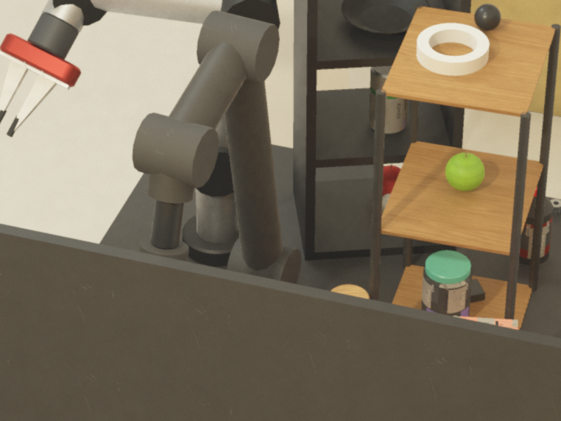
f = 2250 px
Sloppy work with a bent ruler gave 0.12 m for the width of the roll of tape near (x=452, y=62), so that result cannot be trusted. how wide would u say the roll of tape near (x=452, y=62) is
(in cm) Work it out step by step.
Depth ≈ 347.9 cm
Edges: (417, 49), (488, 49)
Size in pixels = 488 − 417 = 71 px
Actual size = depth × size in pixels / focal length = 347.9 × 71 / 2250 = 11.0 cm
